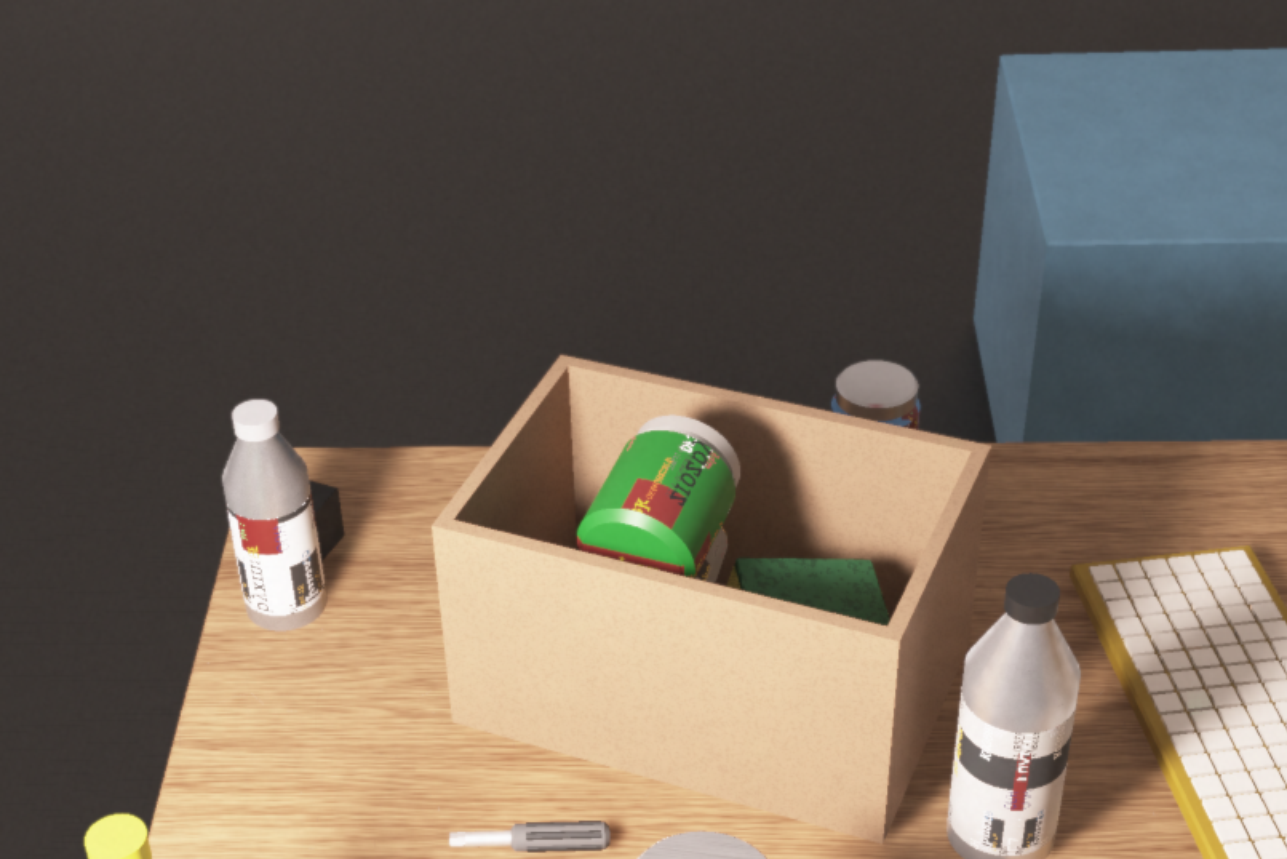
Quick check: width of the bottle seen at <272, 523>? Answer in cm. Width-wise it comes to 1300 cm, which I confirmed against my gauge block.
About 6 cm, going by the photo. Is 1300 cm a typo?

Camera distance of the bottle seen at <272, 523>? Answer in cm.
144 cm

